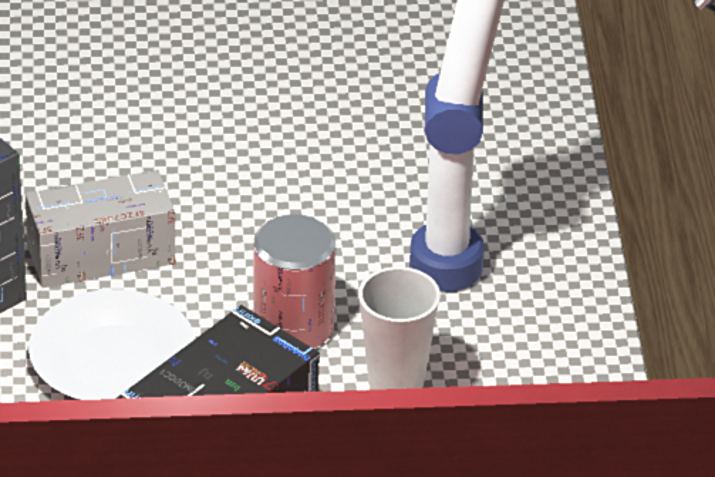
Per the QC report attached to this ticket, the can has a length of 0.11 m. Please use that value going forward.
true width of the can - 0.07 m
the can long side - 0.11 m
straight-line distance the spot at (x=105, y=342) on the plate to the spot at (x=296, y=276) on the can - 0.2 m
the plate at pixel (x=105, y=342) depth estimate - 3.39 m
